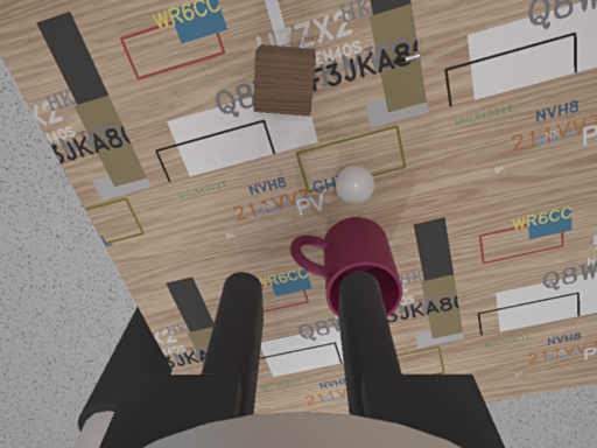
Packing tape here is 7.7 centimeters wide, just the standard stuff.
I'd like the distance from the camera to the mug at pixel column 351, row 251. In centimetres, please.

40.5 centimeters

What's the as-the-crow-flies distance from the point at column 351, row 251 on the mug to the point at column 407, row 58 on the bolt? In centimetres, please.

16.8 centimeters

